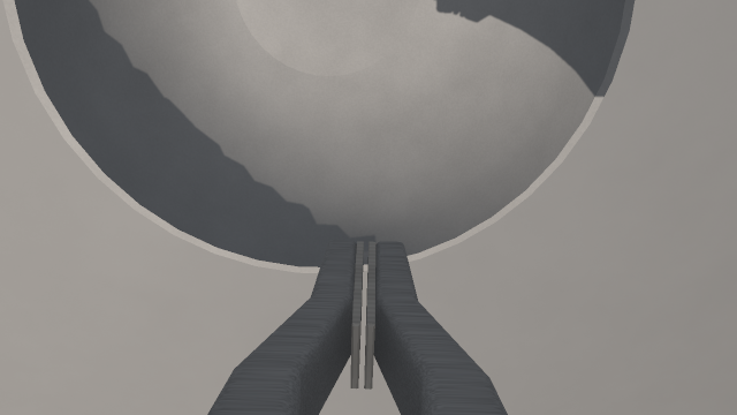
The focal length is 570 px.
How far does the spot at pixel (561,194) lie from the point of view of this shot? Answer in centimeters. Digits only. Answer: 29.1
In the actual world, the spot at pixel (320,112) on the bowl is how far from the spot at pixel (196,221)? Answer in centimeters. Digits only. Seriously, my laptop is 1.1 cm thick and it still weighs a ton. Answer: 7.4
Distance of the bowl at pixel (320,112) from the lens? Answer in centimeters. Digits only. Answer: 24.6
